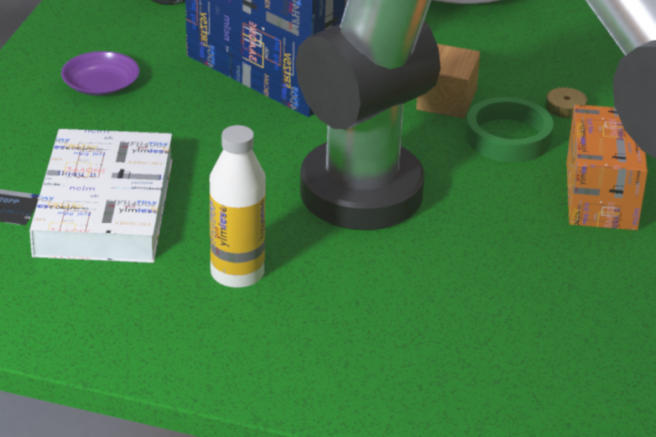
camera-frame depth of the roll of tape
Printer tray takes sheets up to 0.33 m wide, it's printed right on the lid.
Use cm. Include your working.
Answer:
Actual span ≈ 9.3 cm
Edge pixels: (466, 124), (551, 134)
Span in the image = sqrt((551 - 466)^2 + (134 - 124)^2) = 86 px
Focal length ≈ 1680 px
Distance from the camera = focal length * actual span / span in the image = 1680 * 9.3 / 86 = 181.7 cm
